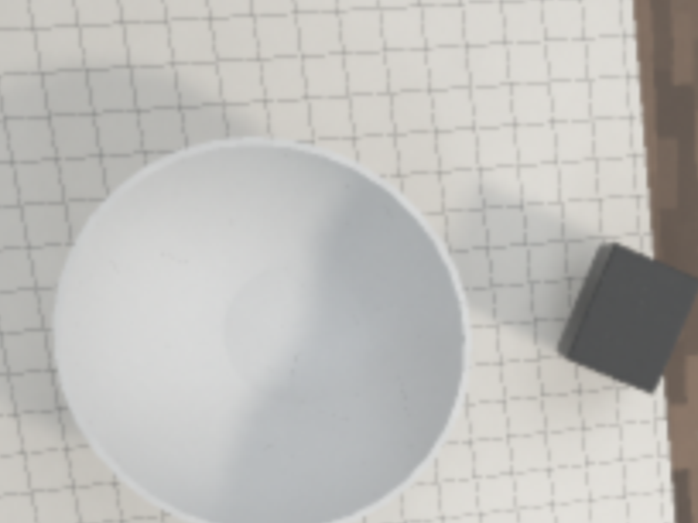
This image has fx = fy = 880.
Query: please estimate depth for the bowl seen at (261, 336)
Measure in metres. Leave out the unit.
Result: 0.44
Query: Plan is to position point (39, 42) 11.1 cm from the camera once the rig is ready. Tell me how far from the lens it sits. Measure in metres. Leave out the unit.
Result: 0.459
